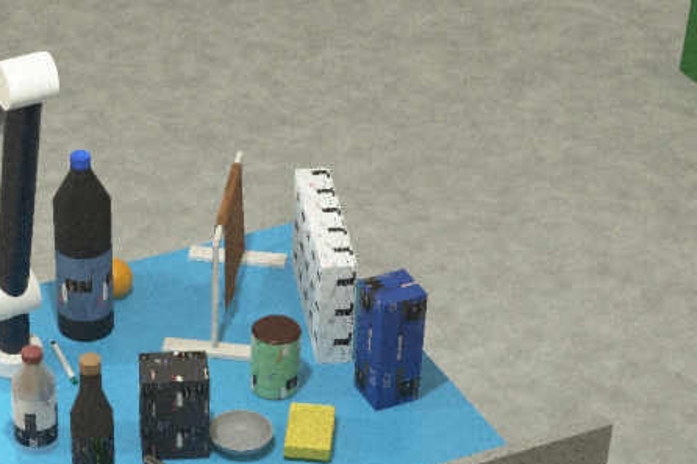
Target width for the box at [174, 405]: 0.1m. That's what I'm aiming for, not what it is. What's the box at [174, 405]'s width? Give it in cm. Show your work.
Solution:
Depth ≈ 281.7 cm
Edge pixels: (139, 405), (208, 405)
Size in the image = 208 - 139 = 69 px
Focal length ≈ 2000 px
Actual size = depth * size in the image / focal length = 281.7 * 69 / 2000 = 9.7 cm
